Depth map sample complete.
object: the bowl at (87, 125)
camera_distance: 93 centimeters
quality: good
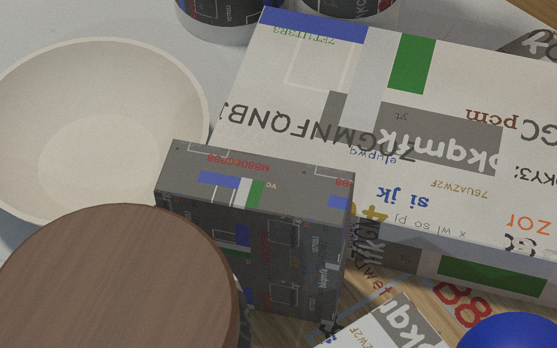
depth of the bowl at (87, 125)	93 centimeters
